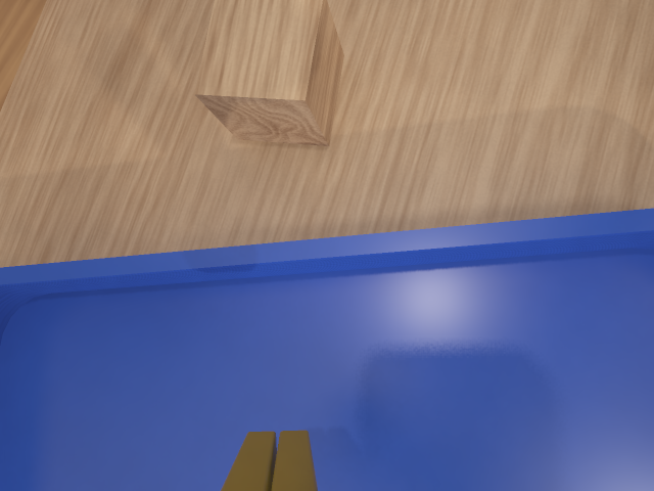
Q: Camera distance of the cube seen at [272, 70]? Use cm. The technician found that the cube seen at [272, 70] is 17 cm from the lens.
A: 17 cm.
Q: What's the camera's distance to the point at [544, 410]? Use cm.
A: About 16.6 cm.
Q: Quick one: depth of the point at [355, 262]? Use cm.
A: About 17.3 cm.
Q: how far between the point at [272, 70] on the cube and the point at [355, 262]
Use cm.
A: About 6.9 cm.
